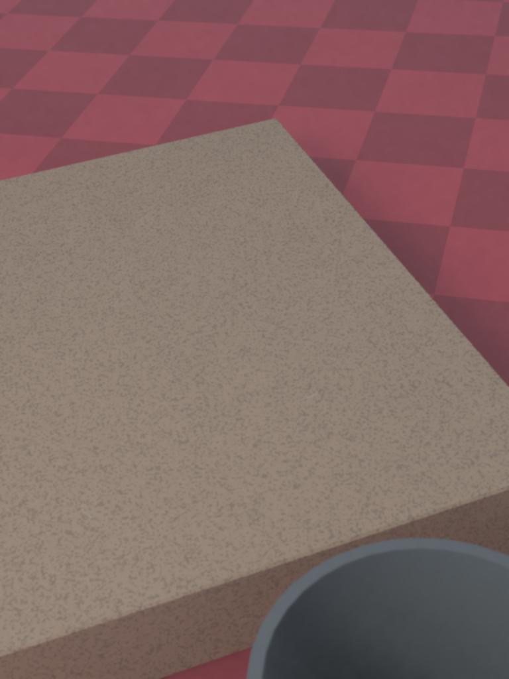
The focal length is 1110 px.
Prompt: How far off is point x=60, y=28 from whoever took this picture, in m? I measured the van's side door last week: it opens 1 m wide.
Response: Somewhere near 0.69 m.

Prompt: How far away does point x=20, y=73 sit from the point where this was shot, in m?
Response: Estimated at 0.64 m.

